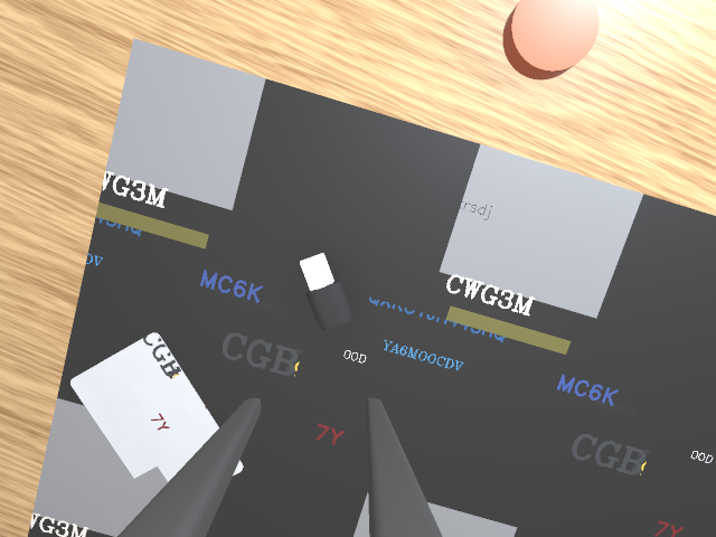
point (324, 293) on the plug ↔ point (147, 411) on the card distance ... 11.4 centimeters
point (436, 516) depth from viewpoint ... 21.6 centimeters
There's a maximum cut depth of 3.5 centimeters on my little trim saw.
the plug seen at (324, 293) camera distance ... 18.8 centimeters
